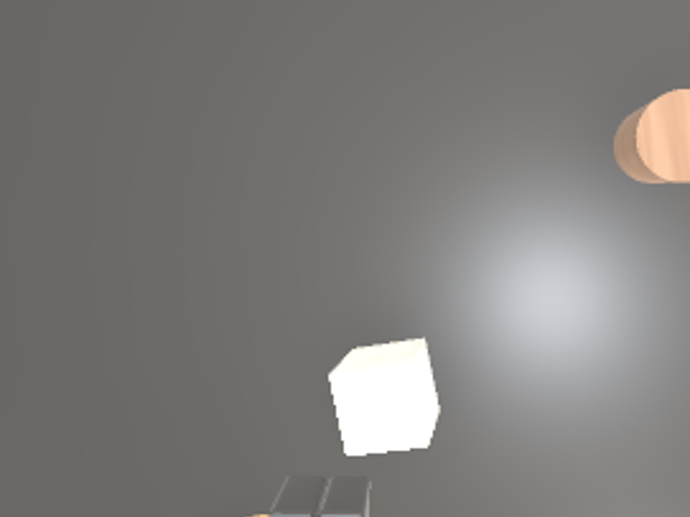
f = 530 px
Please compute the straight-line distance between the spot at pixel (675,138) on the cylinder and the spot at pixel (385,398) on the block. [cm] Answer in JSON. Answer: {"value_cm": 15.4}
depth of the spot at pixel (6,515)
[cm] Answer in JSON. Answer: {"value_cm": 35.3}
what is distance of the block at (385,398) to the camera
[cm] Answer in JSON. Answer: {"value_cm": 23}
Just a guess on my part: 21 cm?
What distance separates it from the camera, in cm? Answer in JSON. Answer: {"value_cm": 23}
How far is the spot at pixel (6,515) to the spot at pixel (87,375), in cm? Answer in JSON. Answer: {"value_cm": 10.7}
